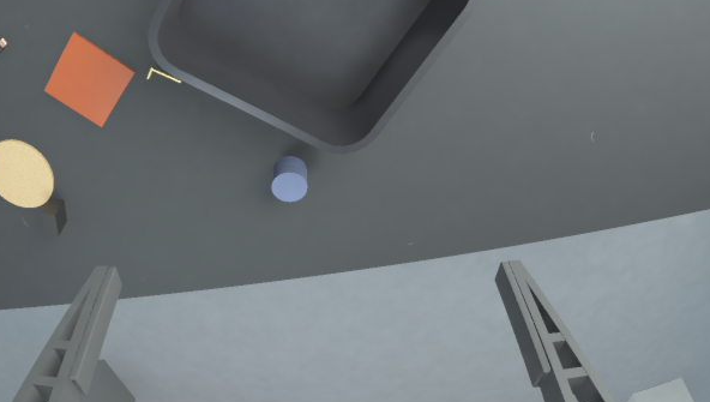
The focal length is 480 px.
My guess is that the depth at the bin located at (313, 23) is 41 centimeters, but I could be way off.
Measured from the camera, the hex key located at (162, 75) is 44 centimeters away.
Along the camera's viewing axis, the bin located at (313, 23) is 43 centimeters out.
